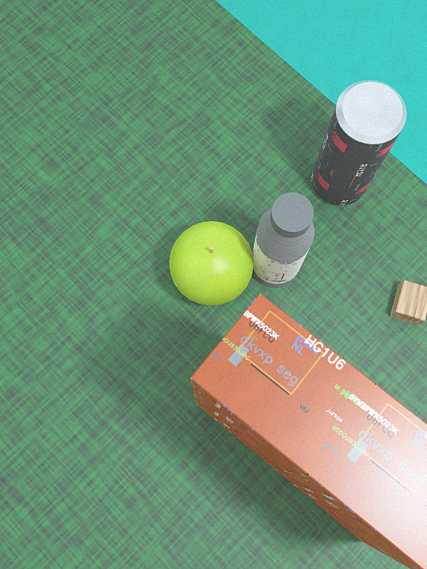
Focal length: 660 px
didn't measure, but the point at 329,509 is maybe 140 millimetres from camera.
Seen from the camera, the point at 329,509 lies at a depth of 492 millimetres.
